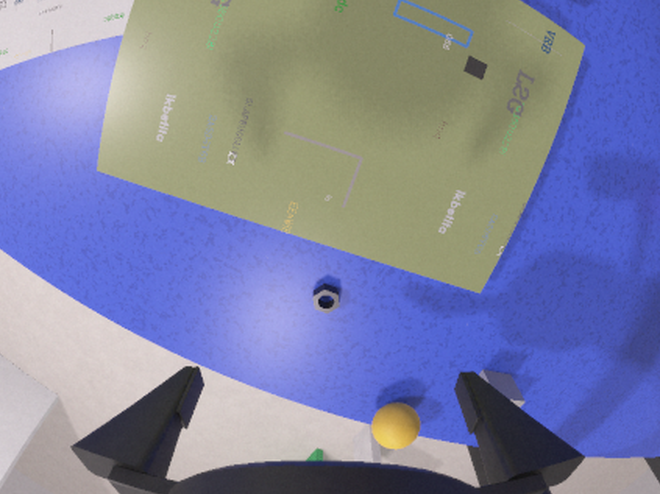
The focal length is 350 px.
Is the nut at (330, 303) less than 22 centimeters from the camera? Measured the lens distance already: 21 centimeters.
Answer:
Yep.
